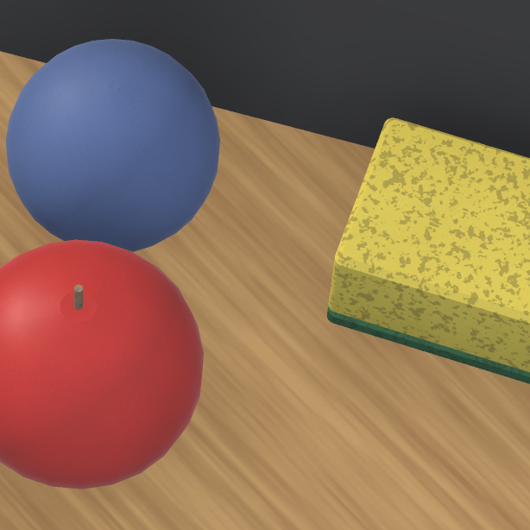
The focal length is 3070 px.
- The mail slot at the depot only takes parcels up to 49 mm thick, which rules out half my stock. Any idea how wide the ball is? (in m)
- 0.065 m
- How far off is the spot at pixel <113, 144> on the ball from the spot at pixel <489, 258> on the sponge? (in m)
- 0.12 m
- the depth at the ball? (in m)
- 0.923 m
